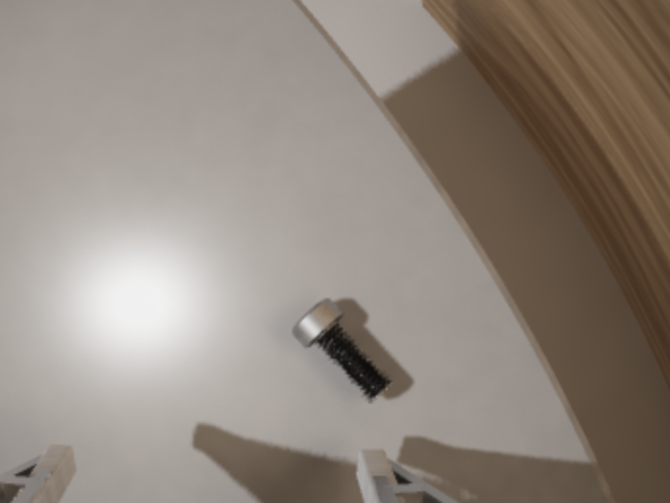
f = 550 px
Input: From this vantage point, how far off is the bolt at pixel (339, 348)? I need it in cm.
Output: 12.3 cm, roughly.
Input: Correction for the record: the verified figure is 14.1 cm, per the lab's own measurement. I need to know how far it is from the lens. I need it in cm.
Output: Based on your figure, 14.1 cm.
